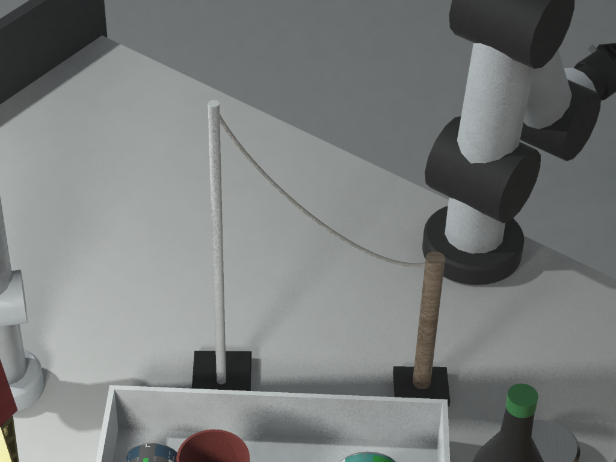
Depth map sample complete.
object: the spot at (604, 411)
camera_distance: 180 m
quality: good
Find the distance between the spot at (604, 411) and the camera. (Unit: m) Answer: 180 m can't be right. It looks like about 1.81 m.
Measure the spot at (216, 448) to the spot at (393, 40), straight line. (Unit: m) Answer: 2.34 m
